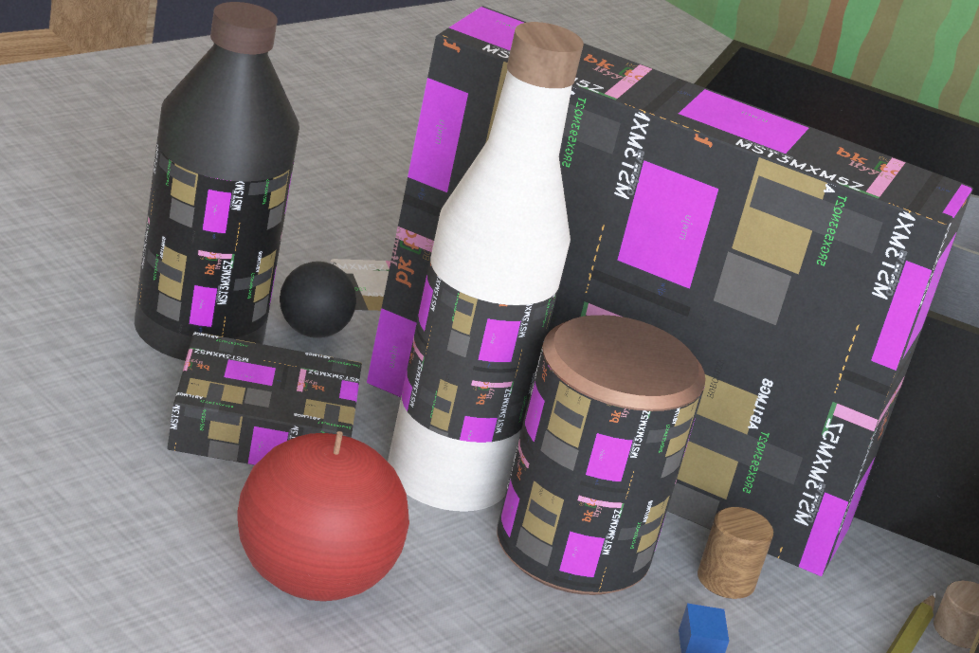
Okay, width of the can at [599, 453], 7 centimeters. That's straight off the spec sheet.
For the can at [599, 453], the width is 7 centimeters.
